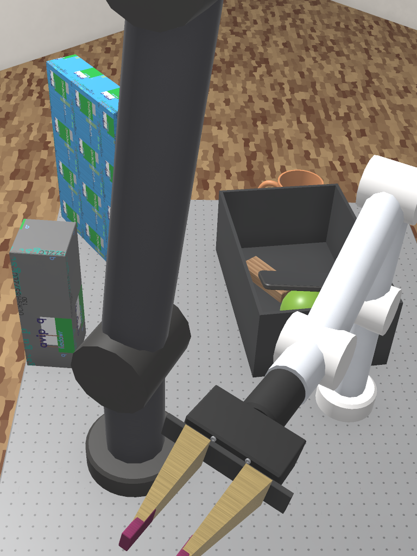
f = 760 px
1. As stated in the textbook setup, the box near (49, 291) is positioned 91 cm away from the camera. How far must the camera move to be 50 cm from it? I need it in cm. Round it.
41 cm.
